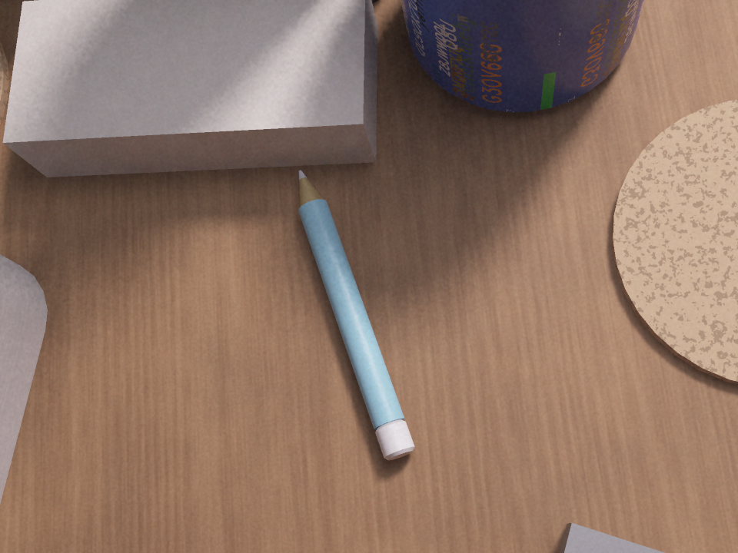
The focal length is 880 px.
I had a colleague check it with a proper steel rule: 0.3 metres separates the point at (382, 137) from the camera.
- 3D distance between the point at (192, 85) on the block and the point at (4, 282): 0.086 metres
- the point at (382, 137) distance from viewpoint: 0.3 metres
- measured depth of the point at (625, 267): 0.271 metres
